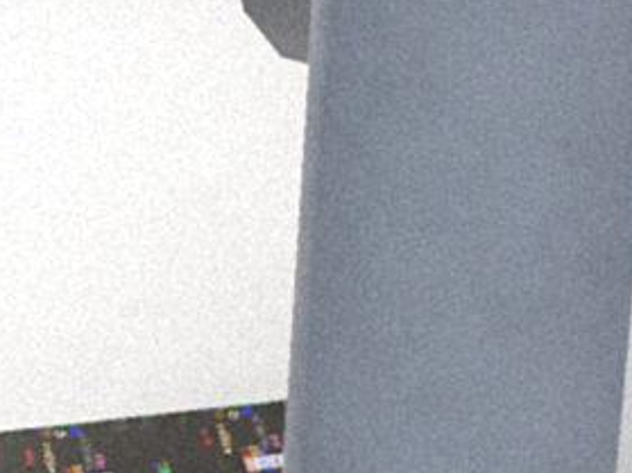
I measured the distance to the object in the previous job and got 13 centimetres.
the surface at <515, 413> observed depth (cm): 65
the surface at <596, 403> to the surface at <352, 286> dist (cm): 5
